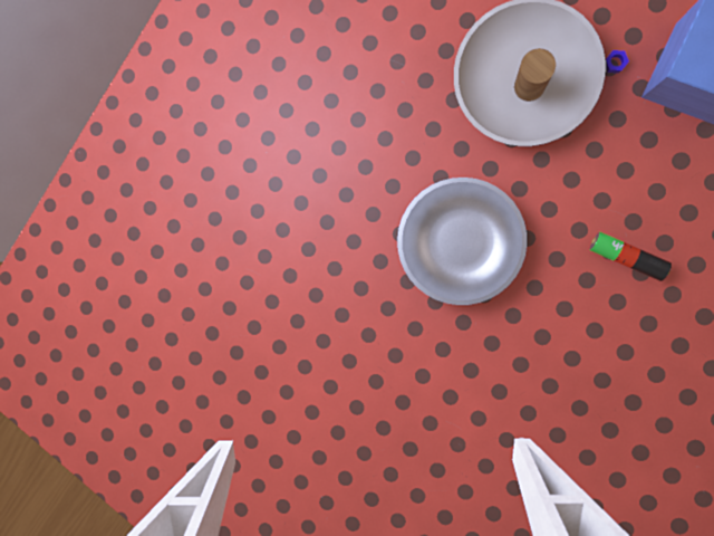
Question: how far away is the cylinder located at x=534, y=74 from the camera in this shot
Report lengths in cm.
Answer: Around 35.5 cm.

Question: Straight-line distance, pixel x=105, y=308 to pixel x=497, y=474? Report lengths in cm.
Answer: Roughly 33.2 cm in a straight line.

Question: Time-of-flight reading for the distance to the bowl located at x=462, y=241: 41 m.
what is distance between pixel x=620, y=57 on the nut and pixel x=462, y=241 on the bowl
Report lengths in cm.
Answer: About 16.2 cm.

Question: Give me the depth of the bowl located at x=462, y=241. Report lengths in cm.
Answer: 41 m can't be right. It looks like about 41.3 cm.

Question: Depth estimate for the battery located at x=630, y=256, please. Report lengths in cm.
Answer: The battery located at x=630, y=256 sits about 38.3 cm away.

